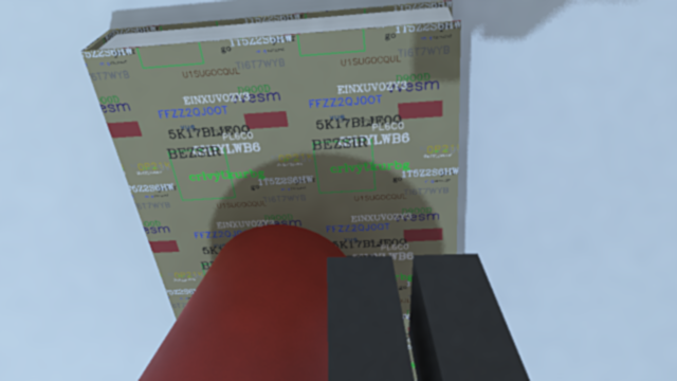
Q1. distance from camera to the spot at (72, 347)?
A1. 32 cm

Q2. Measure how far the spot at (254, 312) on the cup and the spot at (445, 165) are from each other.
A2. 9 cm

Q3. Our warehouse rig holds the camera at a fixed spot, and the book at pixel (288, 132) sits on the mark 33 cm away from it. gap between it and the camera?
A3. 33 cm

